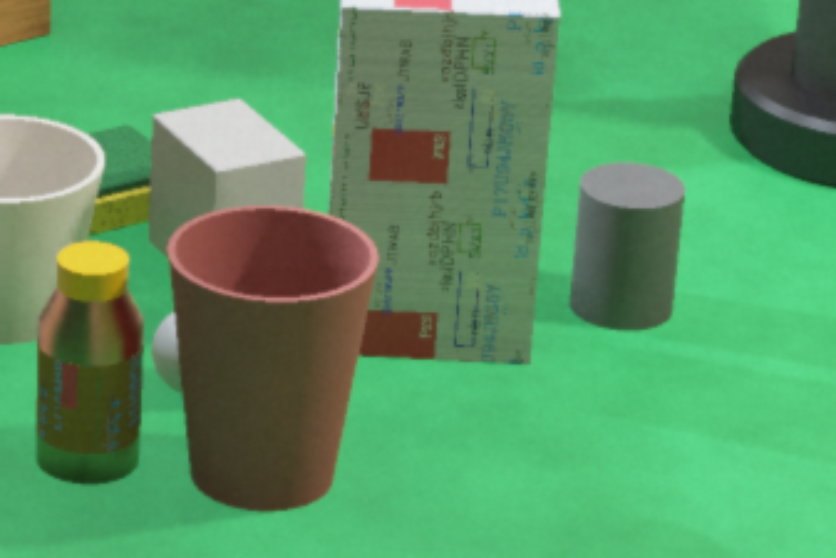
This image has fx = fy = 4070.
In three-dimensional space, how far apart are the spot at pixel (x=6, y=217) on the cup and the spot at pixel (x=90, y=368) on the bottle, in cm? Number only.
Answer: 12
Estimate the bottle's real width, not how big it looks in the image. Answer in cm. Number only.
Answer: 4
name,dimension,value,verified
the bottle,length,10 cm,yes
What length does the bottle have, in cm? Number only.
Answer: 10
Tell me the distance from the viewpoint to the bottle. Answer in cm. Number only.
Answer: 165
